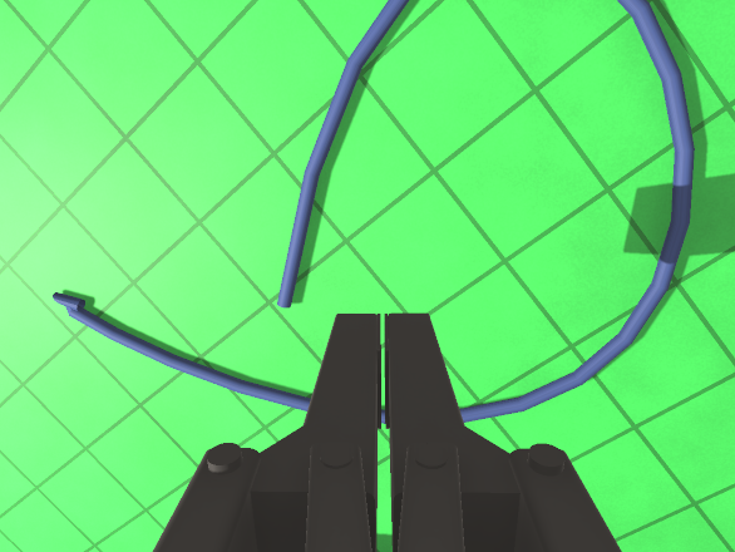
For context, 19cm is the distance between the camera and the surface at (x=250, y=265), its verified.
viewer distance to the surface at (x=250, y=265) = 19cm
